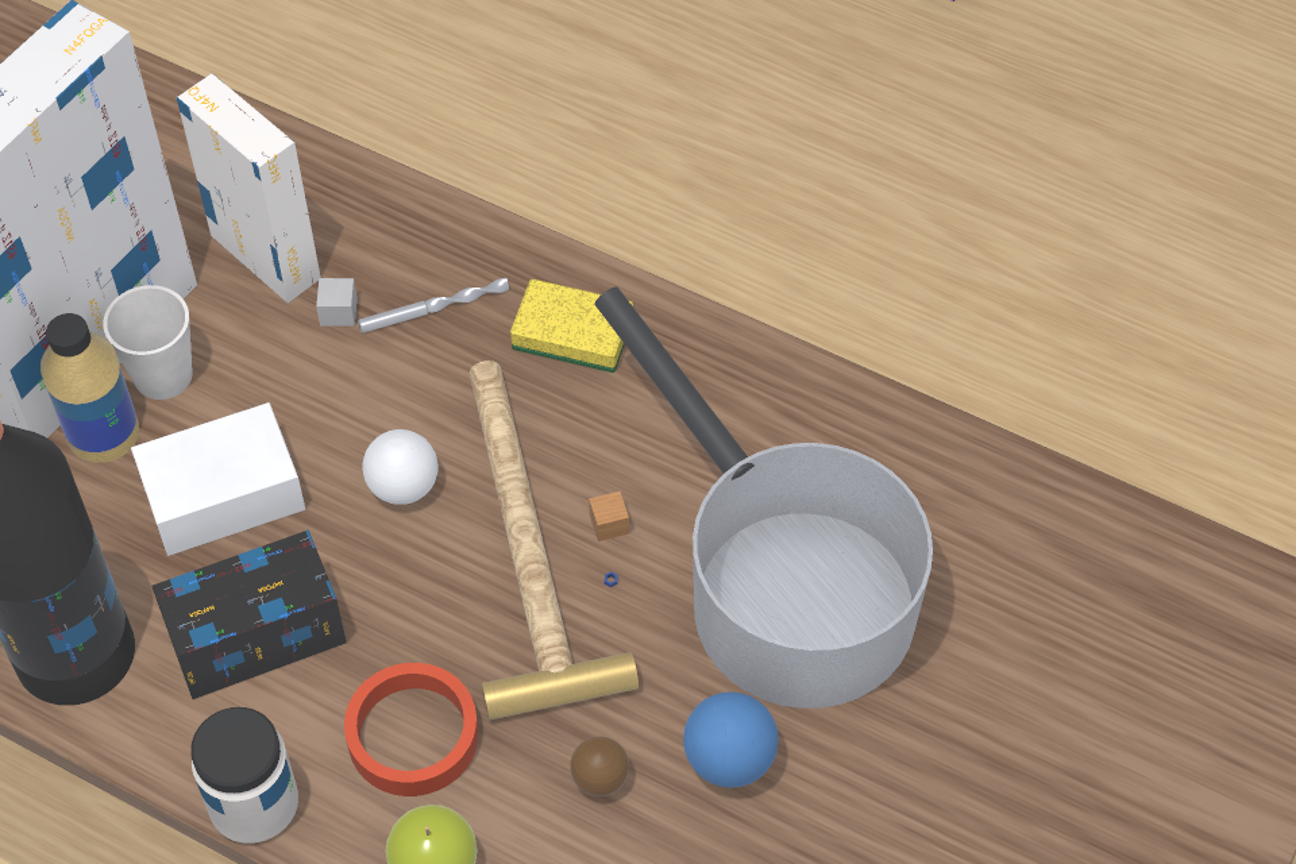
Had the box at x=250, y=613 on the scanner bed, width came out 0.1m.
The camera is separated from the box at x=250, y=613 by 1.4m.
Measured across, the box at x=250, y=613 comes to 0.1m.
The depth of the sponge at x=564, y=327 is 1.6m.
